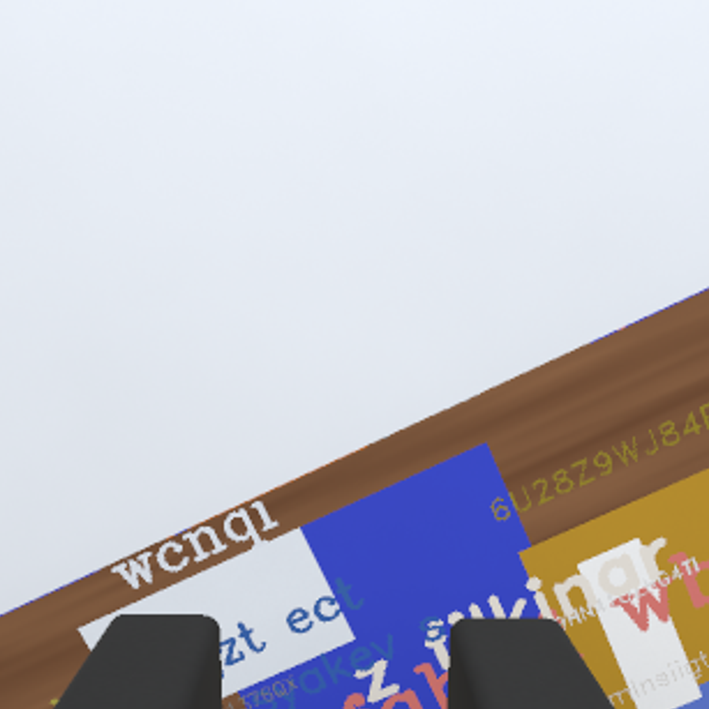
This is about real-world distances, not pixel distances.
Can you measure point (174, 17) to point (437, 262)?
approx 6.8 cm
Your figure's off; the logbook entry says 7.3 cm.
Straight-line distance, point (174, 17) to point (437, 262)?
7.3 cm
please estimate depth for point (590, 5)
Depth: 18.2 cm.
